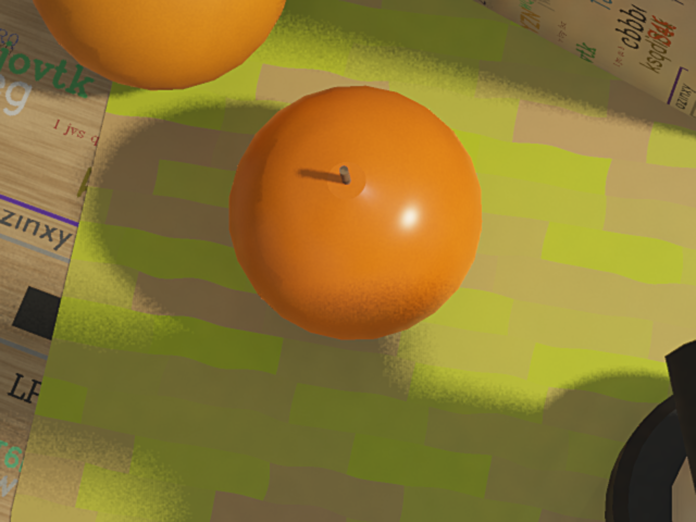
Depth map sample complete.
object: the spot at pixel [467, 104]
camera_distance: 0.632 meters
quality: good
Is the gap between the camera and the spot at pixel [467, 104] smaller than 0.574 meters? No
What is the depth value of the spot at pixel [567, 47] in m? 0.63 meters
